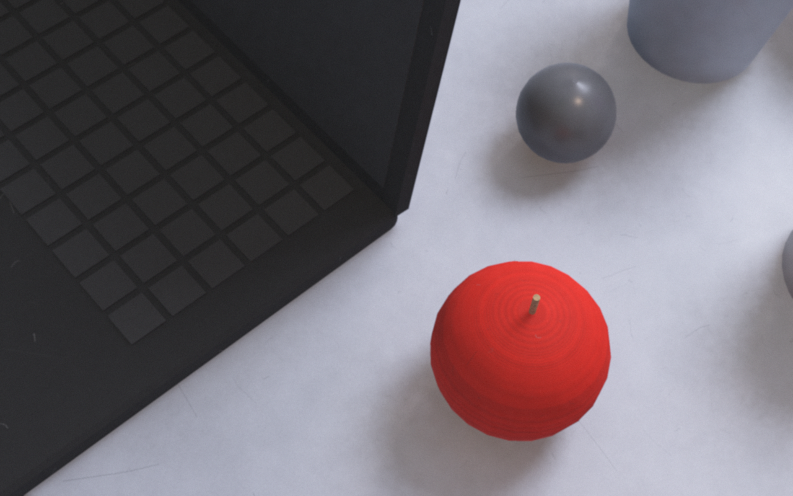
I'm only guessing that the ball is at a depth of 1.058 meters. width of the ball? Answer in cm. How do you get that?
Distance from the camera: about 49.7 cm
Endpoints: (521, 135), (611, 90)
Span in pixels = sqrt((611 - 521)^2 + (135 - 90)^2) = 101 px
Focal length: about 1180 px
Real span = distance from the camera * span in pixels / focal length = 49.7 * 101 / 1180 = 4.3 cm
